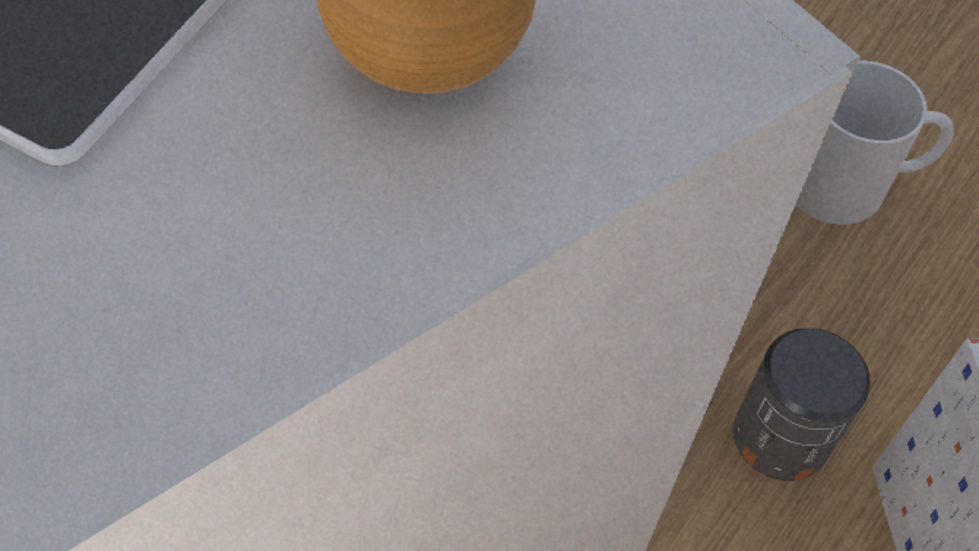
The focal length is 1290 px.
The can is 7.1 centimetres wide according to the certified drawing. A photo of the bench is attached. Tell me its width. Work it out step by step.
Physical span ≈ 7.1 cm (from the question)
Answer: 7.1 cm
